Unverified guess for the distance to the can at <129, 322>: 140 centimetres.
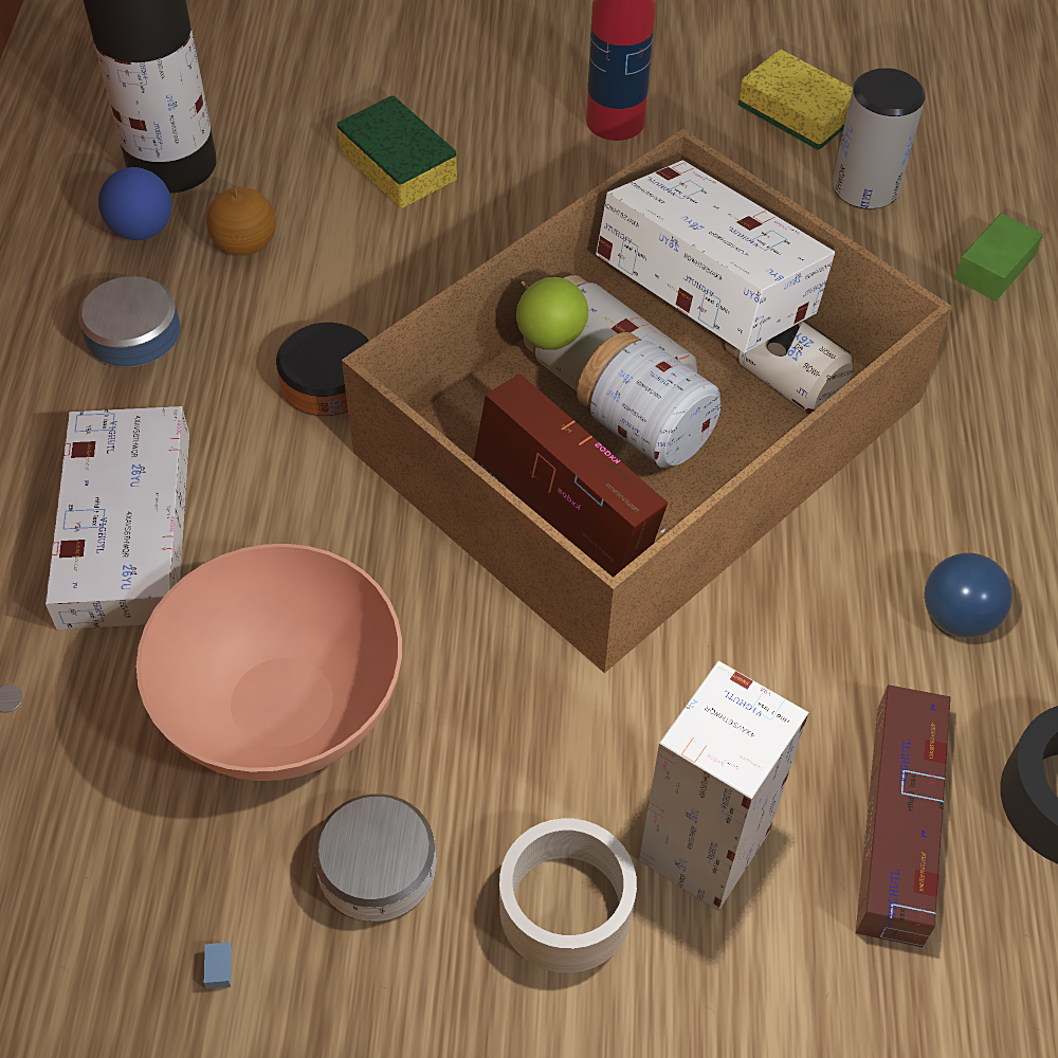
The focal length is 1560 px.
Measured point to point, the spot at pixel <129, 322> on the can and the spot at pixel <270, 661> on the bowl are 36 centimetres apart.
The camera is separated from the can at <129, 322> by 137.4 centimetres.
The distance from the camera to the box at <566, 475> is 119.9 centimetres.
